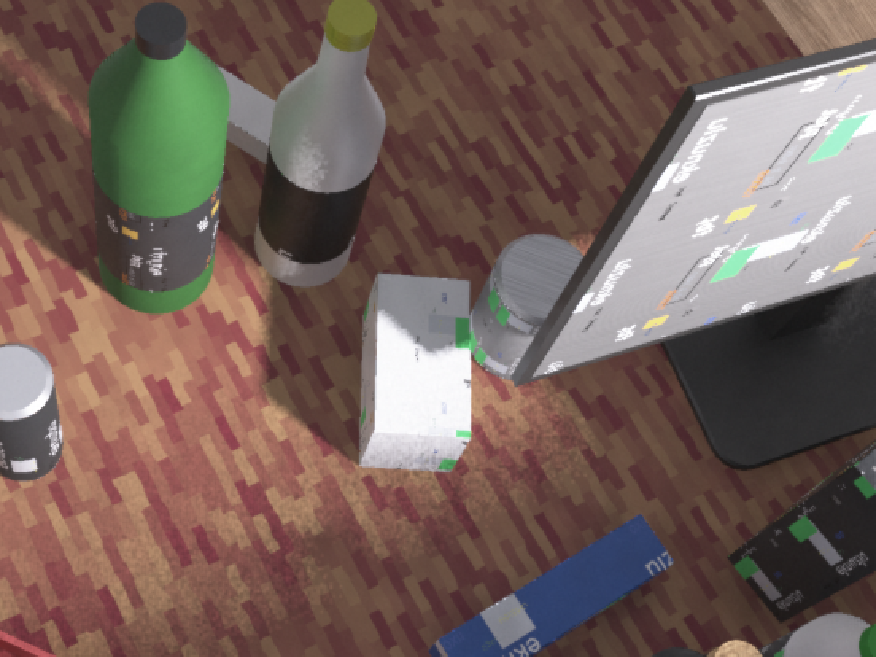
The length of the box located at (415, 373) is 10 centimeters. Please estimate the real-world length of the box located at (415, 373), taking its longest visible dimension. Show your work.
Physical span = 10.0 cm (as stated)
There's nothing to calculate: the length is 10.0 cm.
